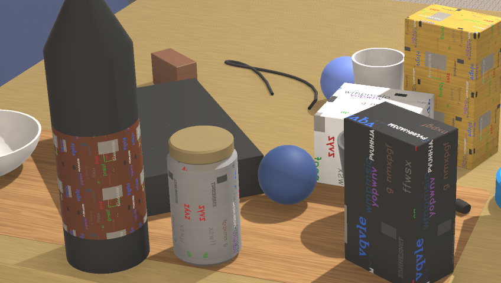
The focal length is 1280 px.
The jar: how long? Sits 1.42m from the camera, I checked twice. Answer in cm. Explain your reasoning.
Distance from the camera ≈ 142.0 cm, as given
Edges: (200, 125), (208, 266)
Apparent size = √((208 − 200)² + (266 − 125)²) = 141 px
Real size = distance from the camera × apparent size / focal length = 142.0 × 141 / 1280 = 15.6 cm
